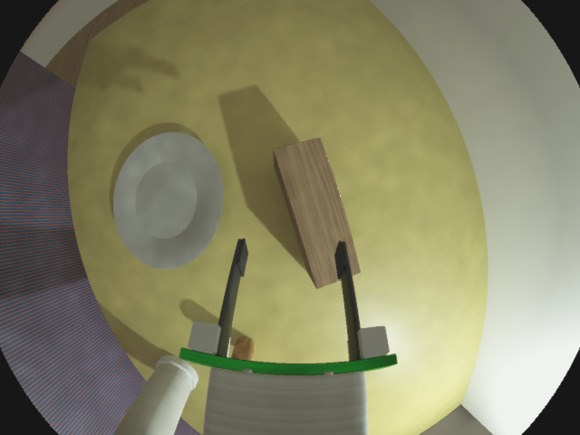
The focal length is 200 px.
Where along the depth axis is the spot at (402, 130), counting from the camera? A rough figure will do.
Approximately 29 cm

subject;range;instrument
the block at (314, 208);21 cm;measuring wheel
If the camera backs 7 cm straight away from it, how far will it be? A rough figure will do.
28 cm

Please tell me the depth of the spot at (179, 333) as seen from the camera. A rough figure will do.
Approximately 27 cm

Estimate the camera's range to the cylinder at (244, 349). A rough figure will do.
Approximately 24 cm

